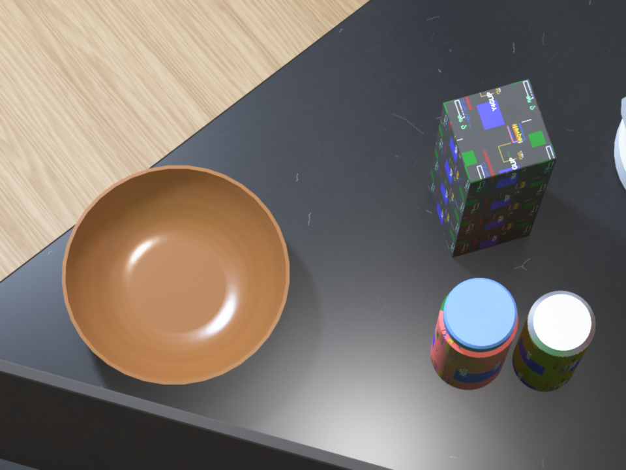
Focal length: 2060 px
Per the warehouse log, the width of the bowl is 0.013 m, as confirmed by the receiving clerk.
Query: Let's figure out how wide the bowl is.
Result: That 0.013 m doesn't fit this picture. I'd estimate 0.19 m.
